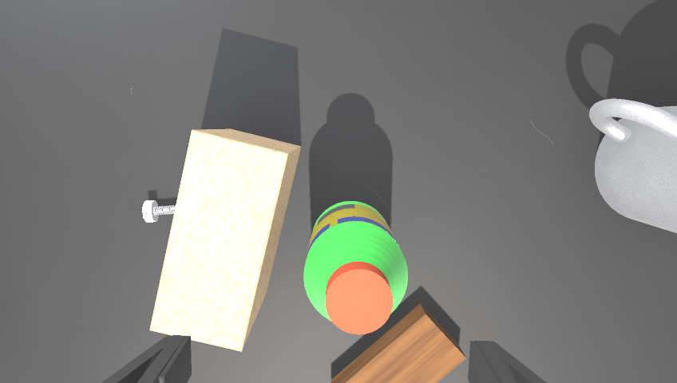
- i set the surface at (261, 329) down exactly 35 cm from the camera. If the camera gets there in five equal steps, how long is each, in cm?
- 7 cm
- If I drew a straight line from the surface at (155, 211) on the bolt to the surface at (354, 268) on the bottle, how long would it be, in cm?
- Roughly 16.7 cm
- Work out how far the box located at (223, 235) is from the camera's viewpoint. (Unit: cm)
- Roughly 24.7 cm
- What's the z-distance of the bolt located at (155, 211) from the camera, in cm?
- Roughly 33 cm
